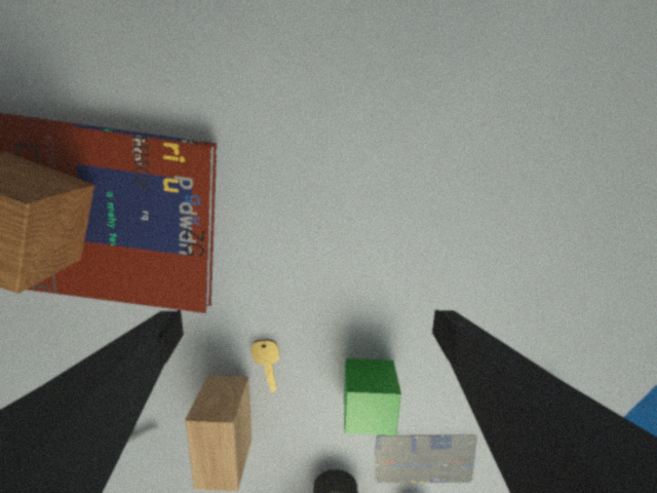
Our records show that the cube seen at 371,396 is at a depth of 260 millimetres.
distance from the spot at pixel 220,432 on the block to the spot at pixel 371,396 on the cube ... 109 millimetres.
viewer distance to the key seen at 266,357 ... 293 millimetres.
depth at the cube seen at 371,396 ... 260 millimetres.
